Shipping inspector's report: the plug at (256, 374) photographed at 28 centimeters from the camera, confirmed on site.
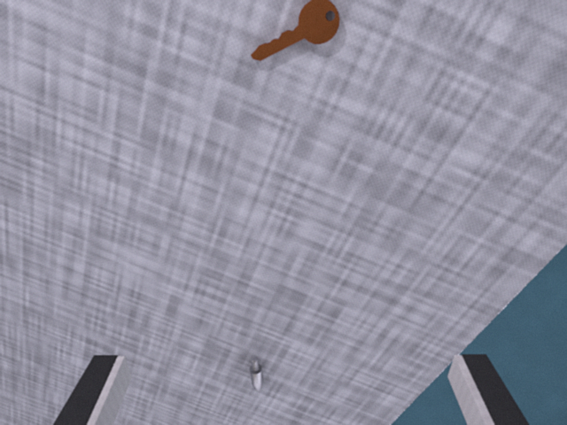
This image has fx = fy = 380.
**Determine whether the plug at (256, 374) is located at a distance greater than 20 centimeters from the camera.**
Yep

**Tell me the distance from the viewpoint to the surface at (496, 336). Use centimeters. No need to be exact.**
102 centimeters

